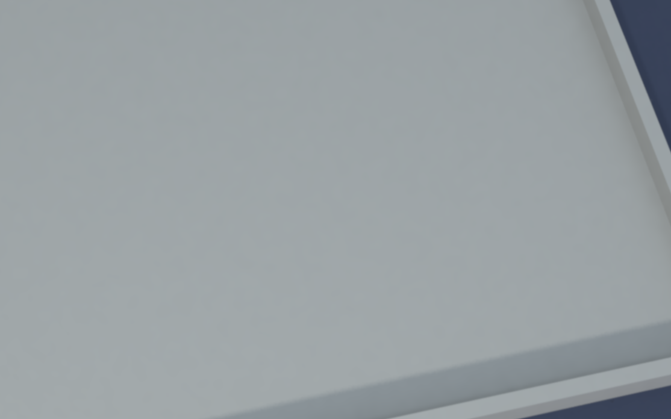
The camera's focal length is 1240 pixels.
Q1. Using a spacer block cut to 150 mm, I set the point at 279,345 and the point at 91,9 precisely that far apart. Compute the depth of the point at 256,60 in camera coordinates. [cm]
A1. approximately 45.6 cm

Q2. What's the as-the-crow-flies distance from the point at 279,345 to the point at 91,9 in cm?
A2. 15 cm

